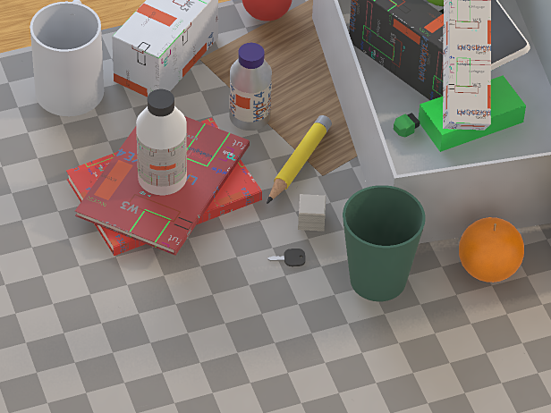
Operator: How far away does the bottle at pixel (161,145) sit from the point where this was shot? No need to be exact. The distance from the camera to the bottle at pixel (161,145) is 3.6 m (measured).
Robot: 3.6 m
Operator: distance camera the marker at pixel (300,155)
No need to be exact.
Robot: around 3.8 m
